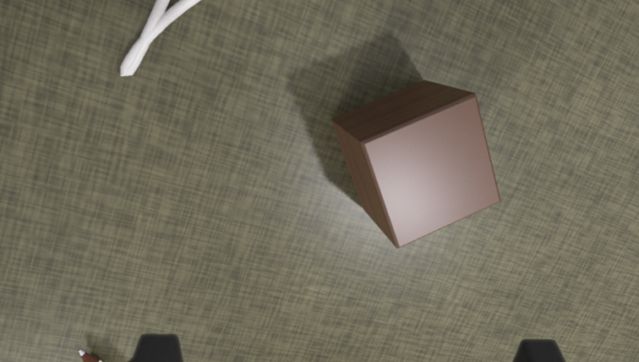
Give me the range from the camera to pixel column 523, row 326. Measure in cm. 34 centimeters
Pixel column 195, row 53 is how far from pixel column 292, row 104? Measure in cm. 5.4 centimeters
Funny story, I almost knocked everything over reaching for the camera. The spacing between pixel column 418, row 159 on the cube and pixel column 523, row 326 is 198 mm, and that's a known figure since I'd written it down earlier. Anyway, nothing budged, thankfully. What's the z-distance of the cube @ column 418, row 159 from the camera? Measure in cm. 22.5 centimeters
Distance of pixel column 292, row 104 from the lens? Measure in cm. 26.3 centimeters
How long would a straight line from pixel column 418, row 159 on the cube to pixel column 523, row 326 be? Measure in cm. 19.8 centimeters
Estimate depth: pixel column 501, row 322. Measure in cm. 34.3 centimeters
